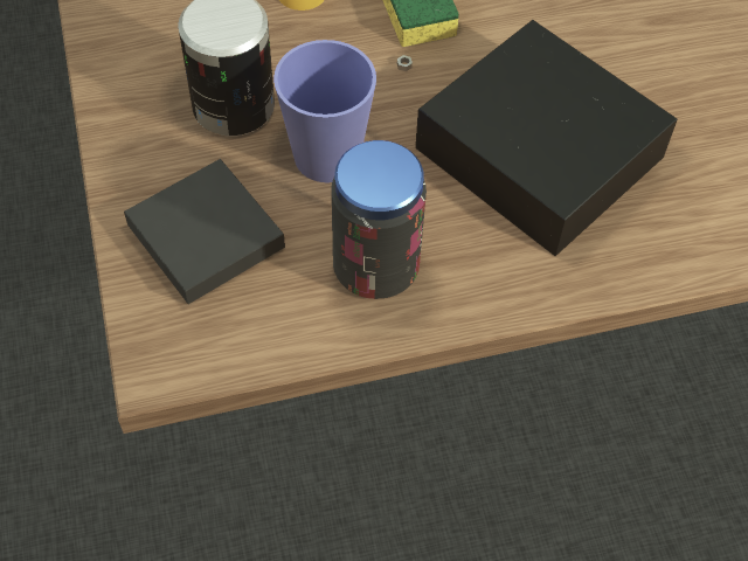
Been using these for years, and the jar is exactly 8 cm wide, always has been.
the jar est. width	8 cm.
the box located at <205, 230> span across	11 cm.
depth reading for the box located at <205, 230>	112 cm.
